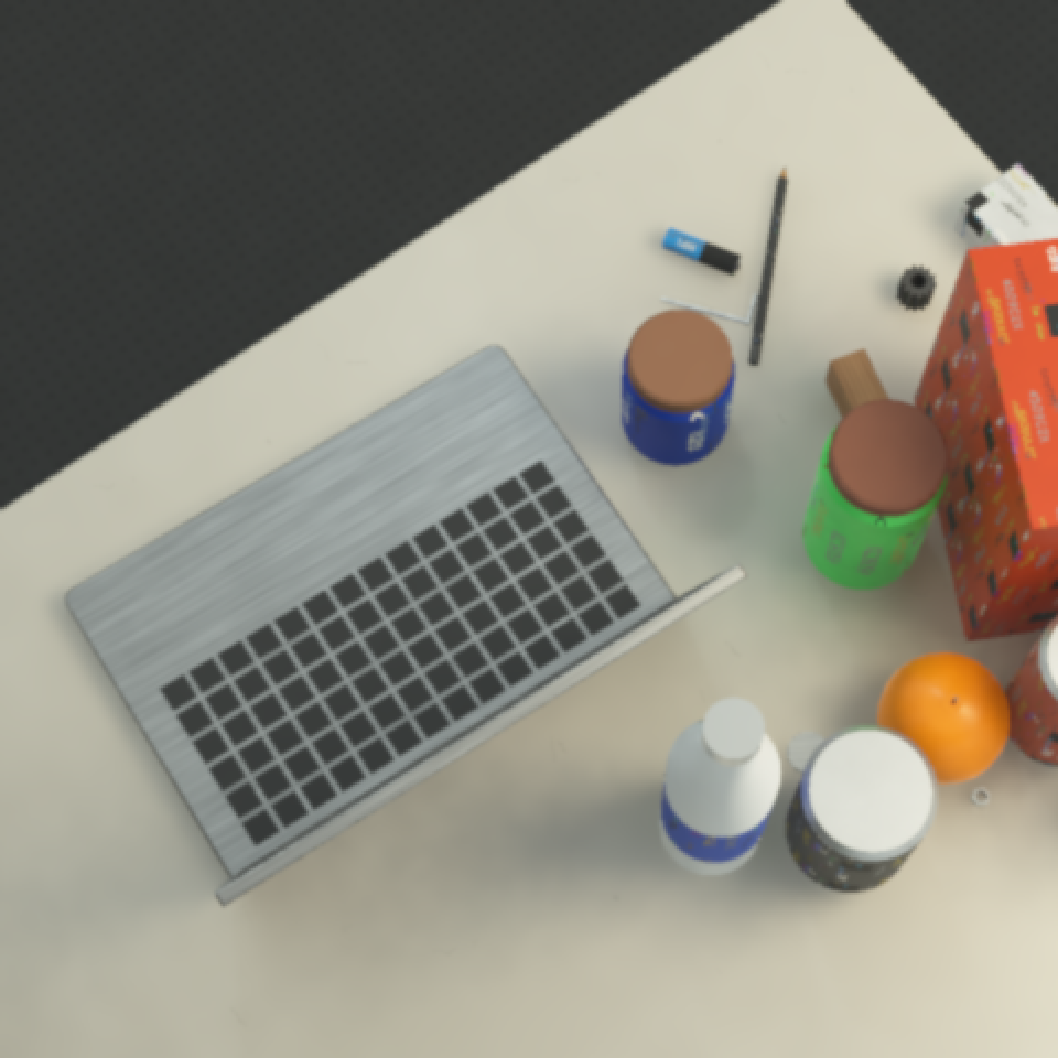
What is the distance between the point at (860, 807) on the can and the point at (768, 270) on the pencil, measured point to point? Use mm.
385 mm
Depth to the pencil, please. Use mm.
1329 mm
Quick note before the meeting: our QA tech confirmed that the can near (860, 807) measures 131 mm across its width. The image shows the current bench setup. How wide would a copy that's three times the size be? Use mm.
393 mm
